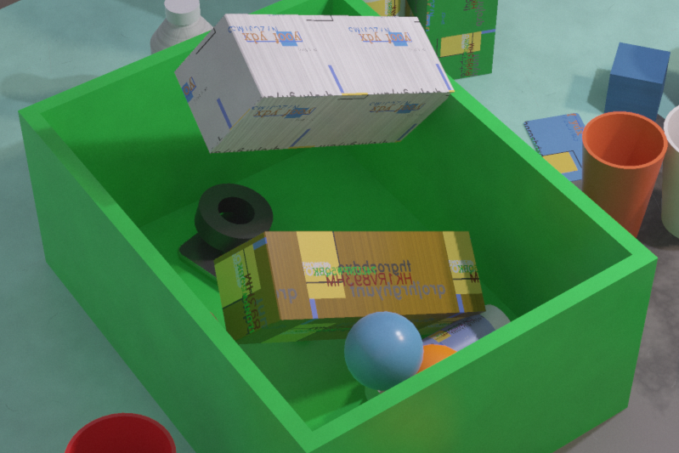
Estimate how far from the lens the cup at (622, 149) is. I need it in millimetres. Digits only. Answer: 1383
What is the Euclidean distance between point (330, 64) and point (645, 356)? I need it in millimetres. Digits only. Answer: 355
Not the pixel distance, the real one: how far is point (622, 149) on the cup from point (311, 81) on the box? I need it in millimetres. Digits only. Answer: 332
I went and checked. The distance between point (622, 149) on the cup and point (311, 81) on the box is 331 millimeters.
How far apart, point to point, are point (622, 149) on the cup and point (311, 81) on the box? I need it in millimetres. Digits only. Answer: 331
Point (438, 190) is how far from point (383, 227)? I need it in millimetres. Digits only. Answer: 72
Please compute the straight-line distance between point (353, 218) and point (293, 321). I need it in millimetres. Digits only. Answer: 270
